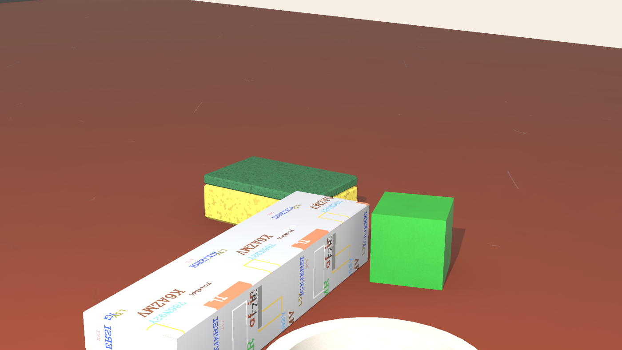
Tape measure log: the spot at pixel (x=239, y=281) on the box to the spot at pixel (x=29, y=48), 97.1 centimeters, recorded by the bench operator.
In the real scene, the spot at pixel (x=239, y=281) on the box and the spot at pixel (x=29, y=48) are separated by 97.1 centimeters, point to point.
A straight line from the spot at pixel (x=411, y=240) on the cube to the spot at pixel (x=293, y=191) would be 9.8 centimeters long.
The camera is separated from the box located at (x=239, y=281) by 39 centimeters.
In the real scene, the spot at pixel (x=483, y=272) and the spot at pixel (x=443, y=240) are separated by 4.7 centimeters, point to point.
